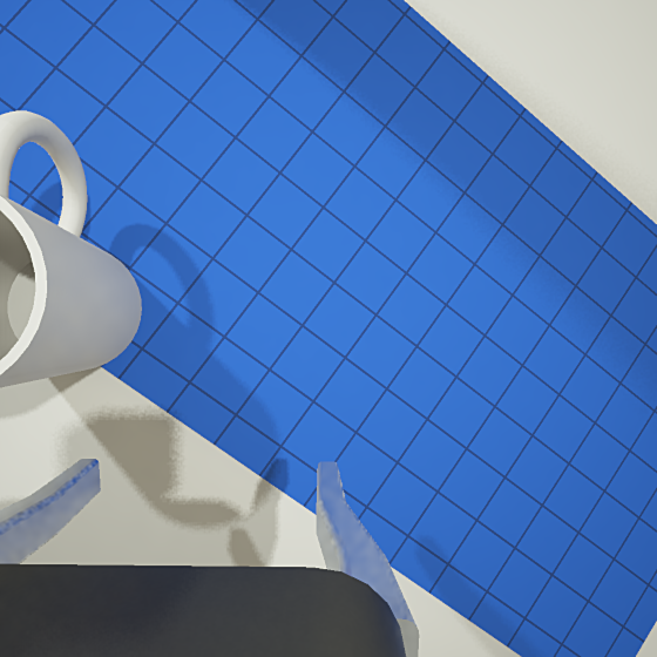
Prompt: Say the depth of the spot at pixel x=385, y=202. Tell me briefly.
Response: The spot at pixel x=385, y=202 sits 10.2 inches from the camera.

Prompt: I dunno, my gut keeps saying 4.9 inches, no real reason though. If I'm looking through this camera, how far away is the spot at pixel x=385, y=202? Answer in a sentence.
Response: The distance from the camera to the spot at pixel x=385, y=202 is 10.2 inches.

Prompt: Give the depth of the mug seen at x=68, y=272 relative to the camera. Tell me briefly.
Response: The mug seen at x=68, y=272 sits 5.8 inches from the camera.

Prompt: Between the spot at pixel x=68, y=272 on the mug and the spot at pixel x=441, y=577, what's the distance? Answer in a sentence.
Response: In the real scene, the spot at pixel x=68, y=272 on the mug and the spot at pixel x=441, y=577 are separated by 9.9 inches, point to point.

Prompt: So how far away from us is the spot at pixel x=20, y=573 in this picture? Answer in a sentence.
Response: The z-distance from the camera to the spot at pixel x=20, y=573 is 2.9 inches.

